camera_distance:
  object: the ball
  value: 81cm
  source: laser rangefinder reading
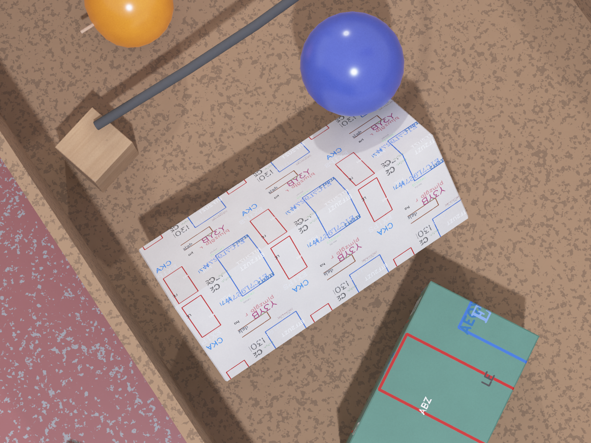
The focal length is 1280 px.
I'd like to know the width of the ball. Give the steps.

Distance ≈ 81.0 cm (from the question)
Opposite edges: (315, 100), (389, 27)
Apparent size = √((389 - 315)² + (100 - 27)²) = 104 px
True size = distance · apparent size / focal length = 81.0 · 104 / 1280 = 6.6 cm
